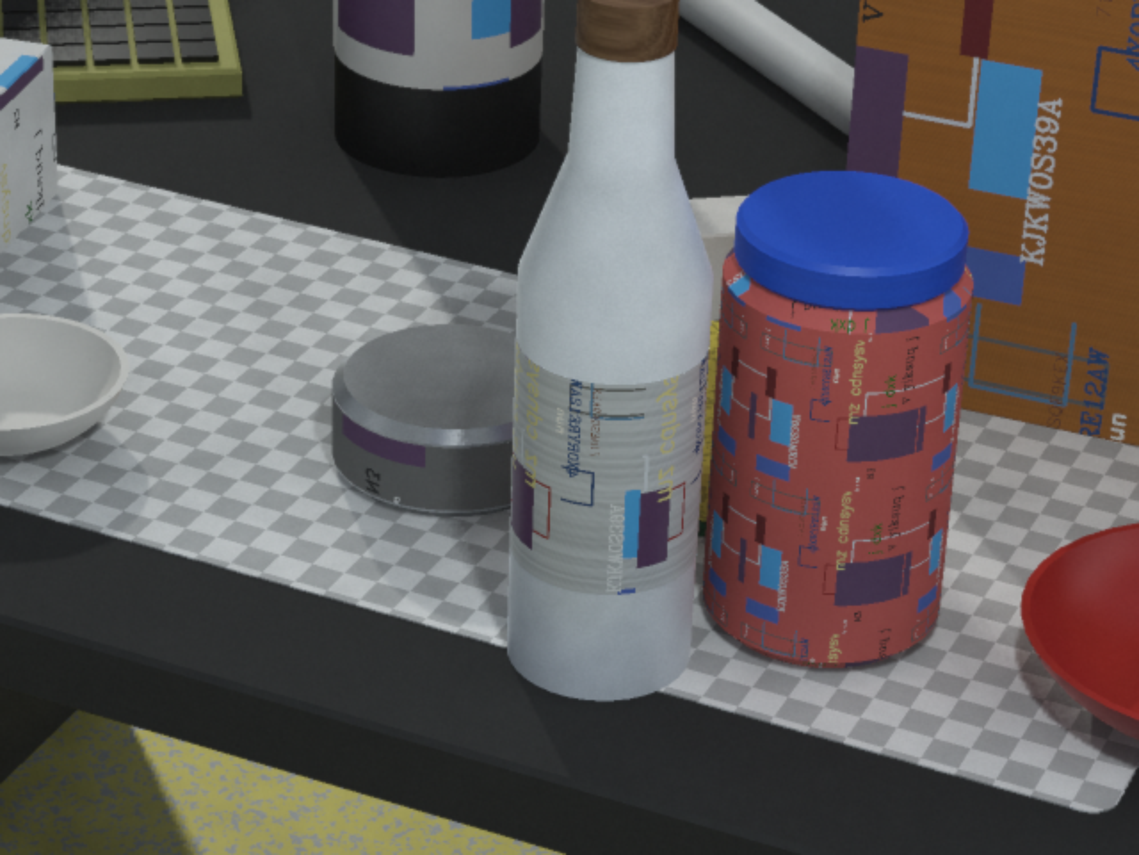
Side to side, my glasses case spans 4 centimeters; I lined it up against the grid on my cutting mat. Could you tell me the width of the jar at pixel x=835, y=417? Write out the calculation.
Depth ≈ 107.6 cm
Endpoints: (713, 408), (958, 430)
Apparent size = sqrt((958 - 713)^2 + (430 - 408)^2) = 246 px
Focal length ≈ 3380 px
Actual size = depth * apparent size / focal length = 107.6 * 246 / 3380 = 7.8 cm
